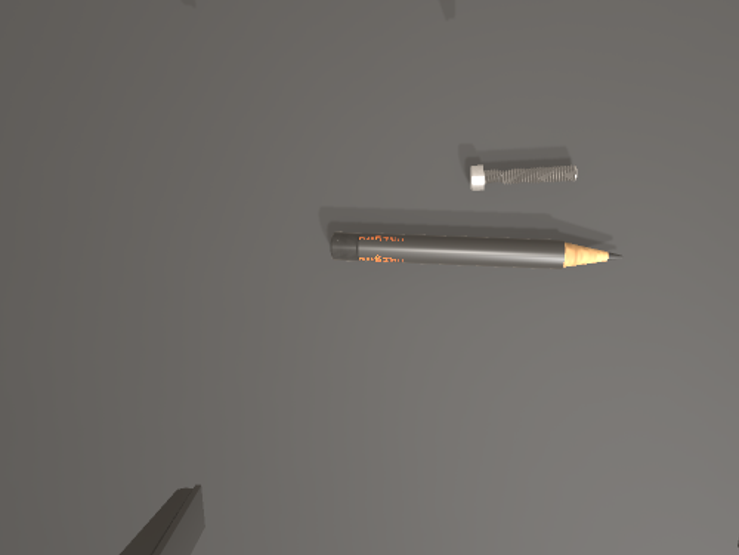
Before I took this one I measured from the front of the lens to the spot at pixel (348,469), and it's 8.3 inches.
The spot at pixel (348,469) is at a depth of 8.3 inches.
